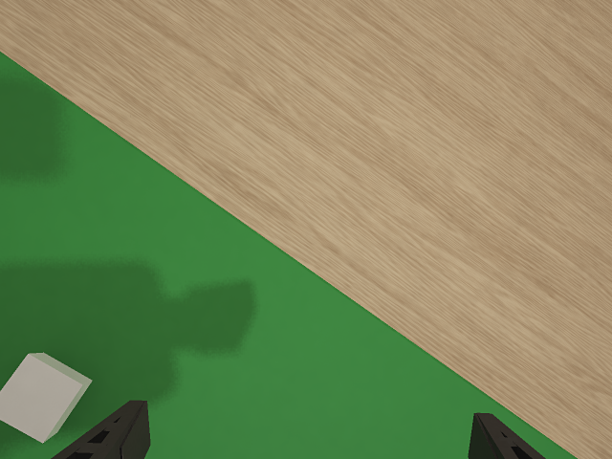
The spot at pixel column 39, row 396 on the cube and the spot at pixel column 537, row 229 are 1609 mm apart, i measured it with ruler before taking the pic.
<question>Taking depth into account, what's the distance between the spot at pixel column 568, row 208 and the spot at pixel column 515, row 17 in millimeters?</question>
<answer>around 720 mm</answer>
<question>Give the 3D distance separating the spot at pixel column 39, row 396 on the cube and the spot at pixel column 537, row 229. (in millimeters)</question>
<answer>1609 mm</answer>
